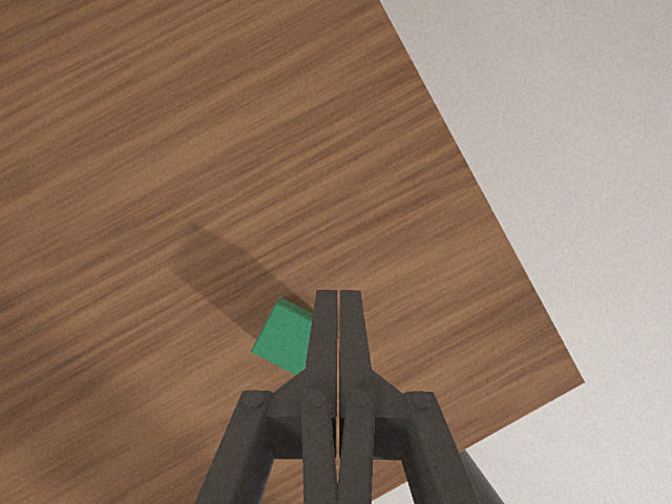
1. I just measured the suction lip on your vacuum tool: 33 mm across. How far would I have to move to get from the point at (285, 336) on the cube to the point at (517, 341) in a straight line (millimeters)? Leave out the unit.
201
